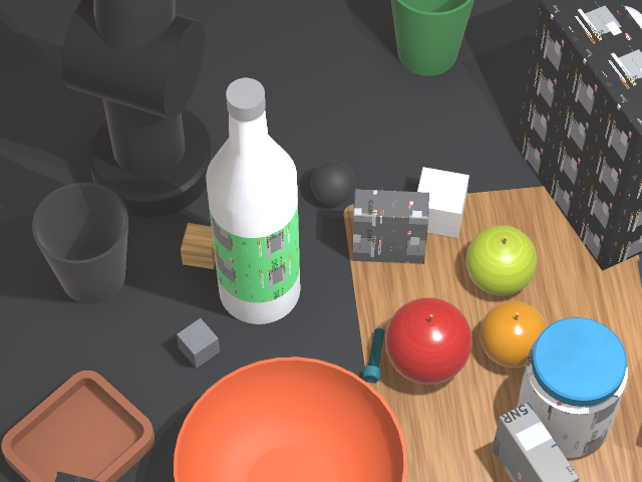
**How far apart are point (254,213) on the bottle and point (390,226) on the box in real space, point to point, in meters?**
around 0.18 m

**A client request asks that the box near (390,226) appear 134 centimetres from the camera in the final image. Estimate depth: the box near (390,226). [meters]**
around 1.47 m

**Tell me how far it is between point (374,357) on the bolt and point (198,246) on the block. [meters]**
around 0.2 m

